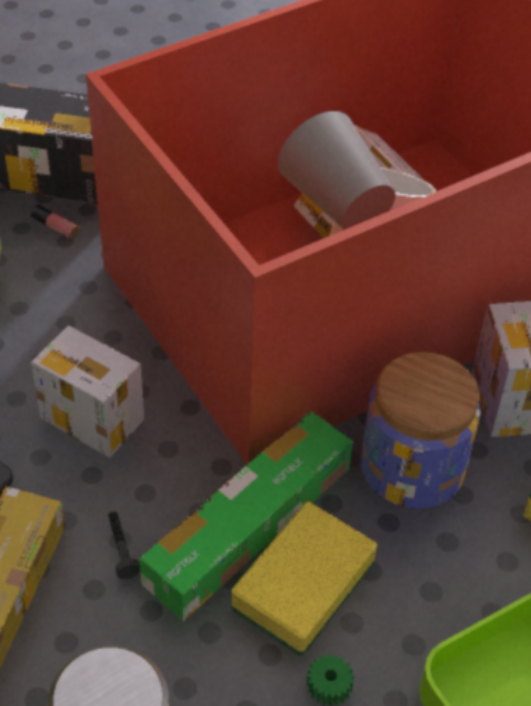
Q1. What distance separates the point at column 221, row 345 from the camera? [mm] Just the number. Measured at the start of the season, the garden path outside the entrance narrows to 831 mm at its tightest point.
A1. 959

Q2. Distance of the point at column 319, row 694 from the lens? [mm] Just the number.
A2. 876

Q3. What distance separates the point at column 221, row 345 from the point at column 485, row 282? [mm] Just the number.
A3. 223

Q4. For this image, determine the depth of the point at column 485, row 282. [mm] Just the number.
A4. 1018

